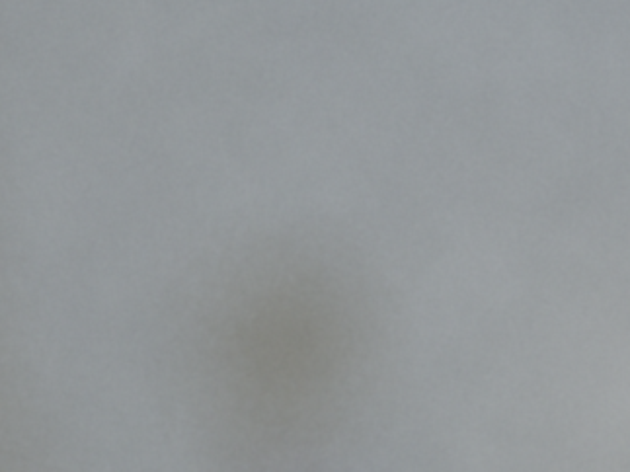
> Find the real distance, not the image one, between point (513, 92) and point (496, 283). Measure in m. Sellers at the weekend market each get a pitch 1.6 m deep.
0.069 m
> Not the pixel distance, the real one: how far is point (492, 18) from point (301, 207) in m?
0.094 m
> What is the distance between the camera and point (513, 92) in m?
0.332 m
